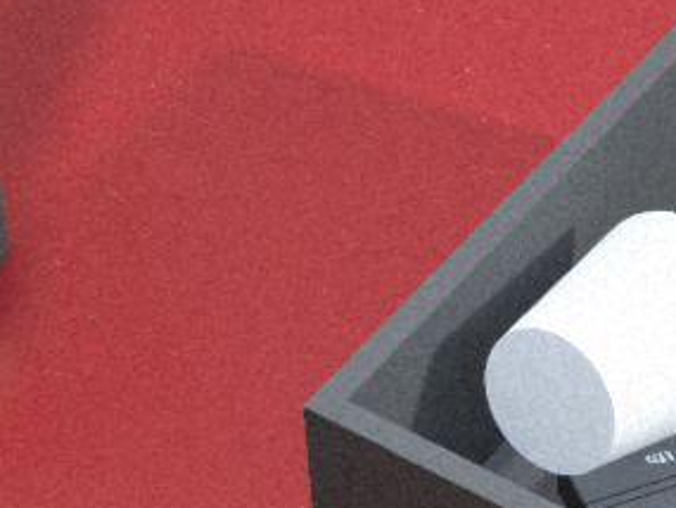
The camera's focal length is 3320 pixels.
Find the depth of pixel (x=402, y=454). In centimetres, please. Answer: 124 cm
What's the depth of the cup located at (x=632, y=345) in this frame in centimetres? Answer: 128 cm
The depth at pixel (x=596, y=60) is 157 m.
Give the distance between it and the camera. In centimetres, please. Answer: About 157 cm, going by the photo. Is 157 m a typo?
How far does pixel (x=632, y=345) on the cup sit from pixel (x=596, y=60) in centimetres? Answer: 32 cm
